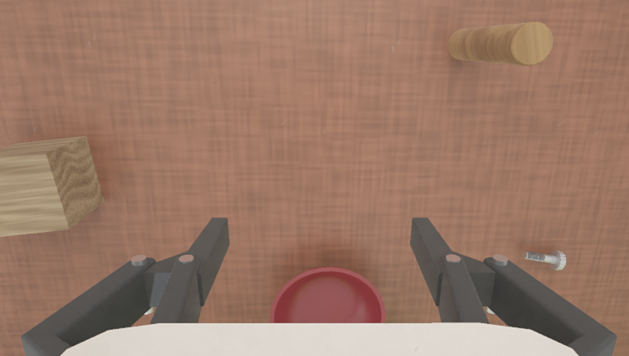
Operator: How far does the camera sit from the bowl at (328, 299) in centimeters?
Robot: Approx. 32.2 cm
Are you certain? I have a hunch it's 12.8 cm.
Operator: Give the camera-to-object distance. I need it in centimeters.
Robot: Approx. 32.2 cm
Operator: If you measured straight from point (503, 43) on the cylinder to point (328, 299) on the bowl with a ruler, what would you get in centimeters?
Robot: Approx. 21.4 cm
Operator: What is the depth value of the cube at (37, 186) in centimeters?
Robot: Approx. 24.6 cm
